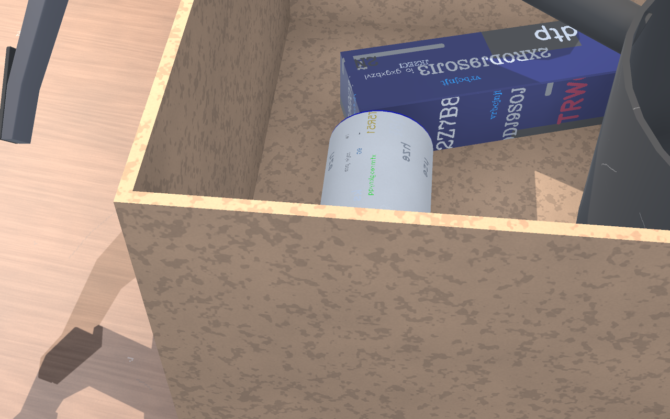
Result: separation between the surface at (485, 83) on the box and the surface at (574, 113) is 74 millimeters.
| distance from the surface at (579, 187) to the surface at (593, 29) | 132 millimeters. |
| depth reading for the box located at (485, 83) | 585 millimeters. |
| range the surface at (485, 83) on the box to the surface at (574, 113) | 74 millimeters. |
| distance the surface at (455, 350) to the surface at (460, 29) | 385 millimeters. |
